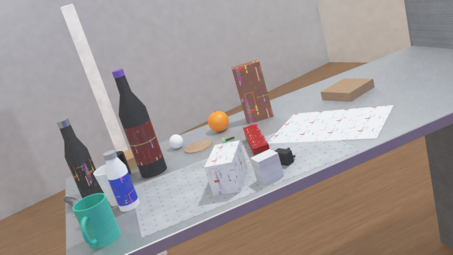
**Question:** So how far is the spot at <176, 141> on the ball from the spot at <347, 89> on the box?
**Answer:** Approximately 0.55 m

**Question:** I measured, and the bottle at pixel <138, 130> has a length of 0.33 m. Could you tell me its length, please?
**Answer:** 0.33 m

